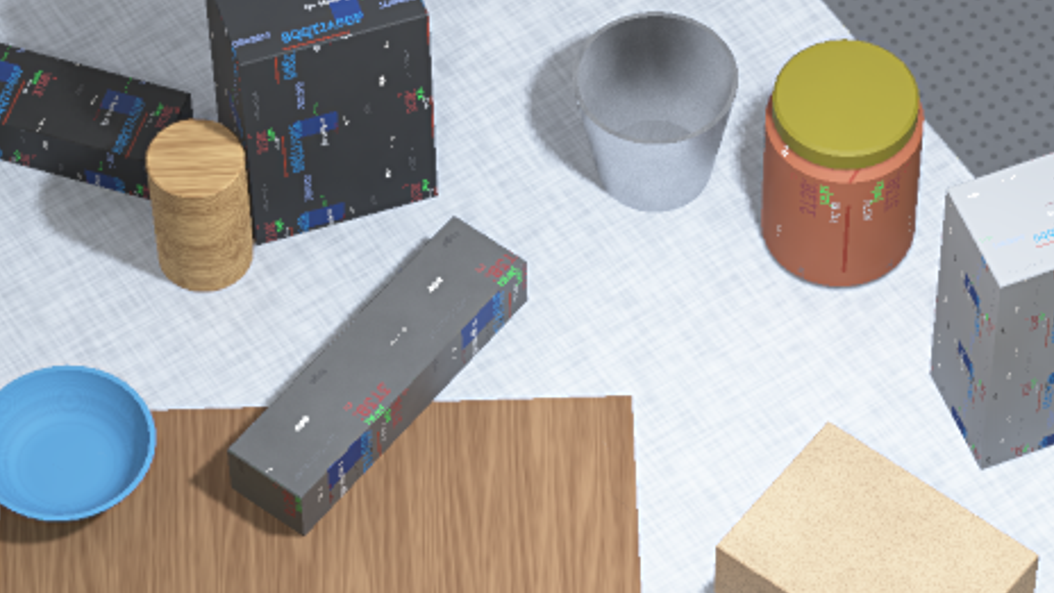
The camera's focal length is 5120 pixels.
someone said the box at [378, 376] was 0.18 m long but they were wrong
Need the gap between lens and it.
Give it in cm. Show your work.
Actual size ≈ 18.7 cm
Edges: (256, 503), (499, 245)
Size in pixels = sqrt((499 - 256)^2 + (503 - 245)^2) = 354 px
Distance from the camera = focal length * actual size / size in pixels = 5120 * 18.7 / 354 = 270.5 cm
